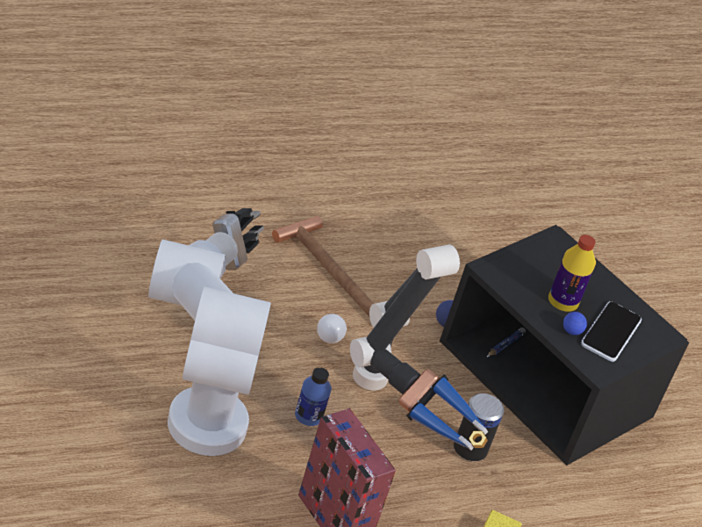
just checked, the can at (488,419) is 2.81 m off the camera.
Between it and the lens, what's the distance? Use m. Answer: 2.81 m
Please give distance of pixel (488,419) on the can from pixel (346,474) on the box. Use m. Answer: 0.31 m
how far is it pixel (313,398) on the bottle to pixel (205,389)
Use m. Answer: 0.2 m
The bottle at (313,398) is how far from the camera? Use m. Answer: 2.82 m
